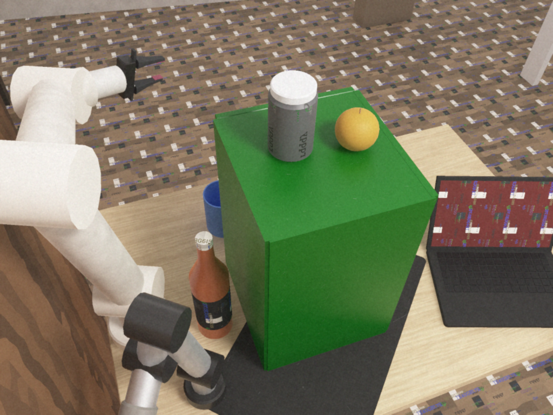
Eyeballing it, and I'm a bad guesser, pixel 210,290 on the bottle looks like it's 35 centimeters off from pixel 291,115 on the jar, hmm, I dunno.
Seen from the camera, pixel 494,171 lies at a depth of 280 centimeters.
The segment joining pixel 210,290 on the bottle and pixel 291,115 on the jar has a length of 38 centimeters.
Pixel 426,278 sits 121 centimeters from the camera.
